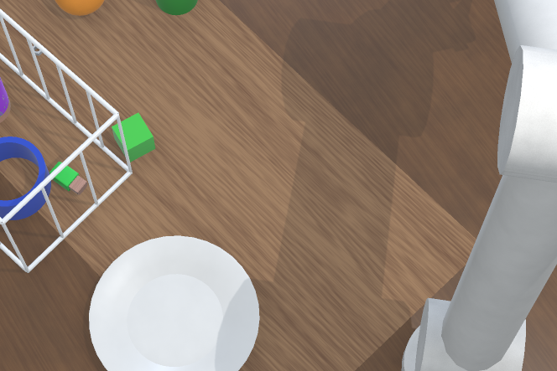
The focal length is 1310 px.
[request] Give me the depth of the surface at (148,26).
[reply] Looks like 67.1 in.
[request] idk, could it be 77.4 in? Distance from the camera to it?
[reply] Estimated at 67.1 in.
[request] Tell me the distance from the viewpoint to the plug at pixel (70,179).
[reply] 63.2 in from the camera.
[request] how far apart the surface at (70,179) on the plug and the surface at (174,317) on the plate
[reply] It comes to 8.5 in.
